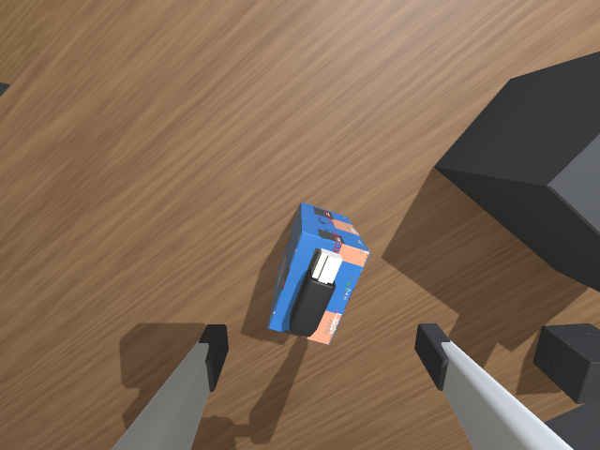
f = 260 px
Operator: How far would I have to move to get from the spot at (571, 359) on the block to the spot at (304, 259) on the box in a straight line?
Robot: 26.1 centimetres
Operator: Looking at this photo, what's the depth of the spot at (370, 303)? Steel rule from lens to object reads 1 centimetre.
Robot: It looks closer to 24.1 centimetres, so I'd double-check that 1 centimetre.
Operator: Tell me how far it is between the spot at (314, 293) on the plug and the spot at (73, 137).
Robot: 21.6 centimetres
